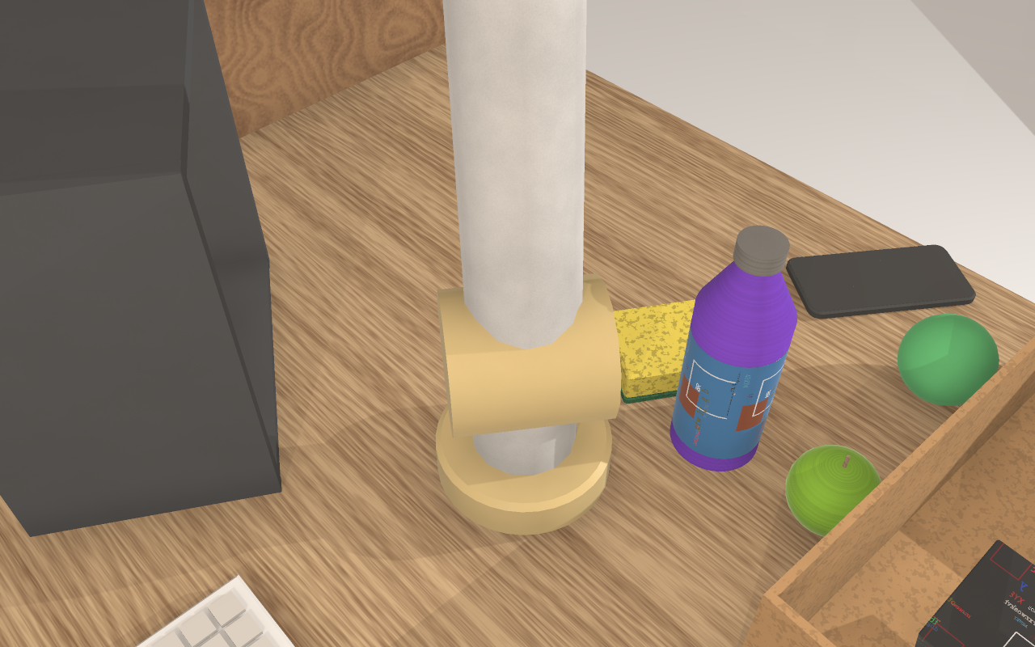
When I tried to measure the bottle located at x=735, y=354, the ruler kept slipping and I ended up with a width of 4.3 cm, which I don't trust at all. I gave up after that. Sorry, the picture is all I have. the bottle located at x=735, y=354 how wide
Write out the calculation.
Distance ≈ 57.1 cm
Endpoints: (689, 333), (783, 362)
Size in the image = sqrt((783 - 689)^2 + (362 - 333)^2) = 98 px
Focal length ≈ 920 px
Real size = distance * size in the image / focal length = 57.1 * 98 / 920 = 6.1 cm
